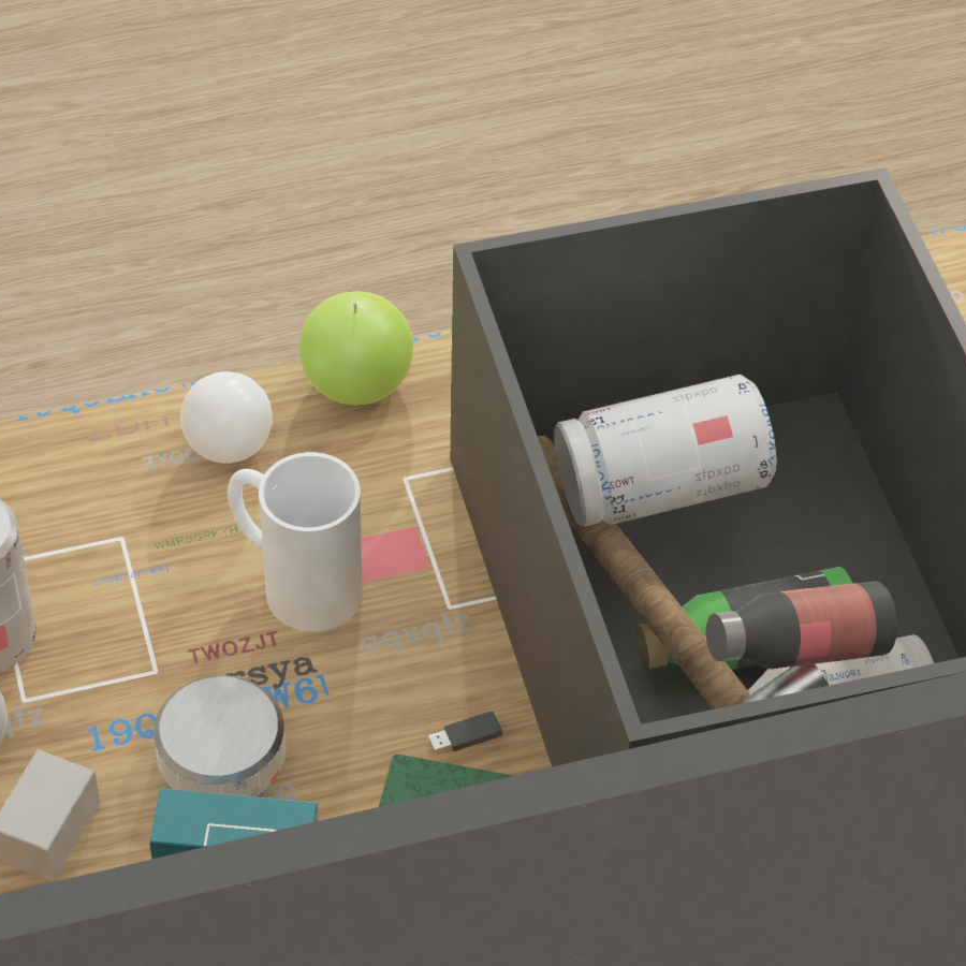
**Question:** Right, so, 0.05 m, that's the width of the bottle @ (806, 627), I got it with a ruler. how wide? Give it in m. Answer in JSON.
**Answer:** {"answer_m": 0.05}

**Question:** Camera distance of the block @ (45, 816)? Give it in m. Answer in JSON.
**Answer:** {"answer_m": 1.82}

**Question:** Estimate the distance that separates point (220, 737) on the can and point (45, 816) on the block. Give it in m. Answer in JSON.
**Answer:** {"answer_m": 0.14}

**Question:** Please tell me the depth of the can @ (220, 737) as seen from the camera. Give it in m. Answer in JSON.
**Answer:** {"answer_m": 1.87}

